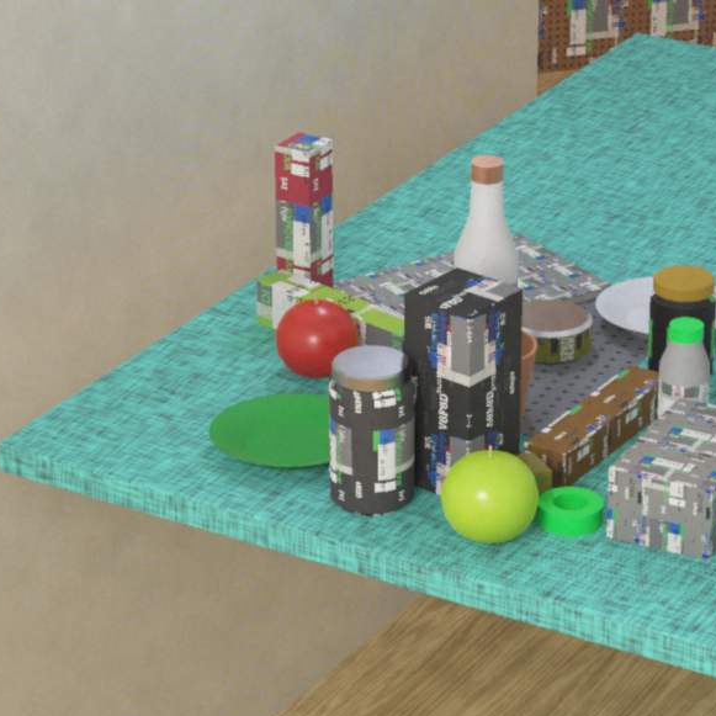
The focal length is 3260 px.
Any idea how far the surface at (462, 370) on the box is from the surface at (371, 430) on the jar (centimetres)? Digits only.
10
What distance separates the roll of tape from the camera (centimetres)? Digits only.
286
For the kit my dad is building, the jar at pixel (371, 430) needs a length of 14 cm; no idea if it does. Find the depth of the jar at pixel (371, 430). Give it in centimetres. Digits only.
285
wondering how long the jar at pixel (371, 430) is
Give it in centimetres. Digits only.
15
